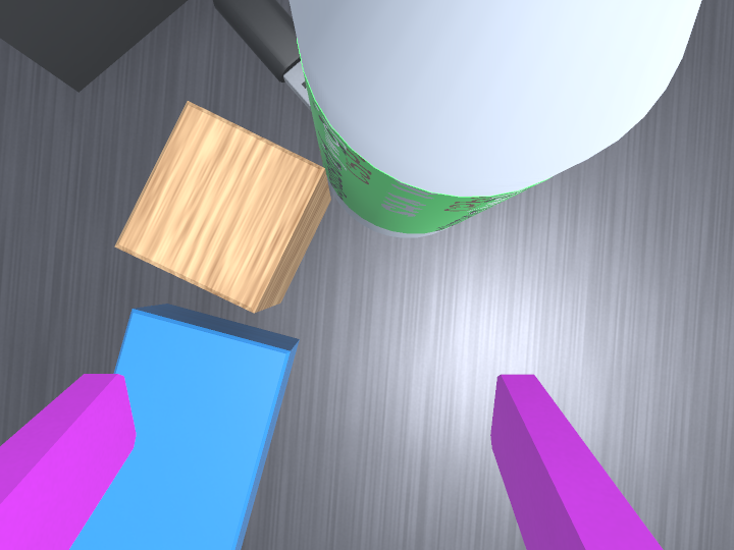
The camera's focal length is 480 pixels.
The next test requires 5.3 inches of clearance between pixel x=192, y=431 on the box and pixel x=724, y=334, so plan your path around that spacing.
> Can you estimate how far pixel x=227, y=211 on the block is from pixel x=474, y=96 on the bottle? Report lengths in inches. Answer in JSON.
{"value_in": 2.6}
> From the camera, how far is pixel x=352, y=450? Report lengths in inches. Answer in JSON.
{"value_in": 5.8}
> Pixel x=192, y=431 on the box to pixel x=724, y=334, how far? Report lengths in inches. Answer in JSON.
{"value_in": 6.3}
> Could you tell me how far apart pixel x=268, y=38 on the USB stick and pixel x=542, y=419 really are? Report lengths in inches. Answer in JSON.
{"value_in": 4.8}
